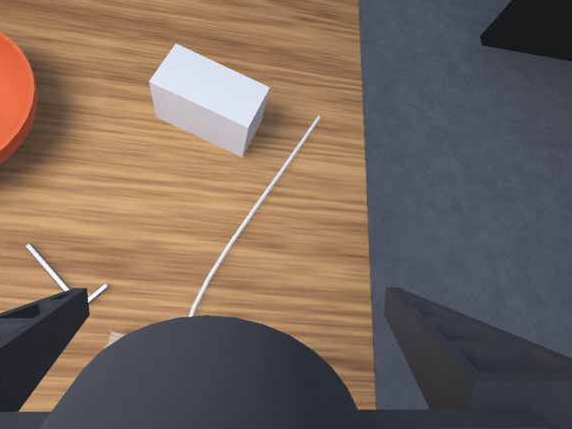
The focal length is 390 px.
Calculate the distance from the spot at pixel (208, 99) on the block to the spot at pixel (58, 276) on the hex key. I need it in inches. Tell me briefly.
Approximately 7.4 inches.

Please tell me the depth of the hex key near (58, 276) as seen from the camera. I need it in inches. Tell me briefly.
11.9 inches, roughly.

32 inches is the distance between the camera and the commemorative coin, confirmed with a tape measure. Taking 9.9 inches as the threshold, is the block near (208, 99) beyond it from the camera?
yes

